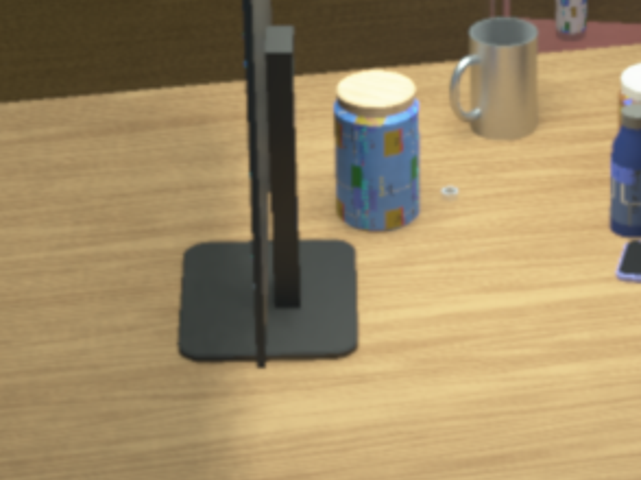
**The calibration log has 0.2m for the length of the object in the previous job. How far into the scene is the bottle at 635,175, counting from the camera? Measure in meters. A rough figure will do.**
3.3

